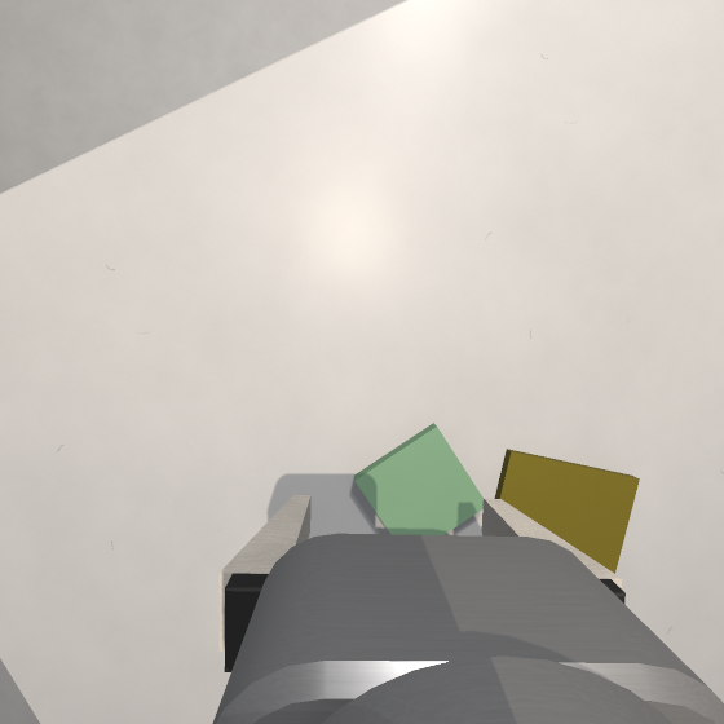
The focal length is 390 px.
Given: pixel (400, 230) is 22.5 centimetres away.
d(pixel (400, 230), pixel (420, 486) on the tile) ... 14.9 centimetres
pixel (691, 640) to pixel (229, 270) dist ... 37 centimetres
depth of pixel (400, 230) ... 22.5 centimetres
